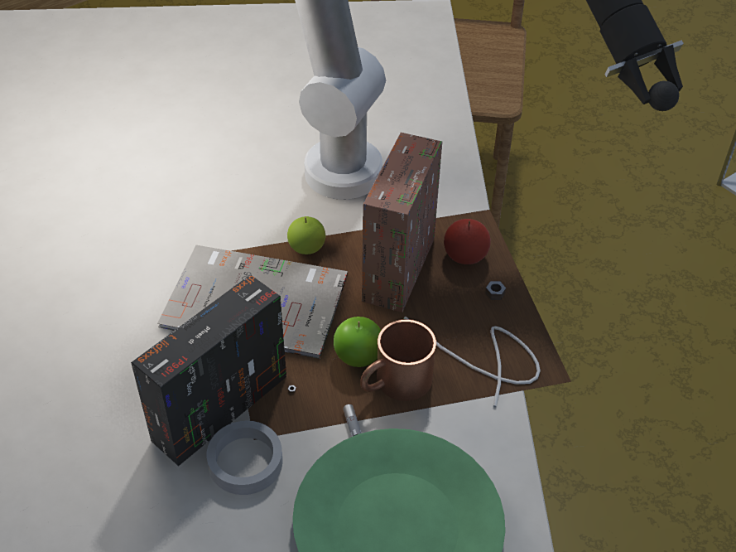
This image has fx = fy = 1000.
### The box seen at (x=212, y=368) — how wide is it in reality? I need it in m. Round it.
Approximately 0.2 metres

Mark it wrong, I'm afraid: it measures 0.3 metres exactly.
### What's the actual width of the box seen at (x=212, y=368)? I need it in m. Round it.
0.3 metres

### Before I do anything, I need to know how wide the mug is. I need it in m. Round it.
Approximately 0.1 metres

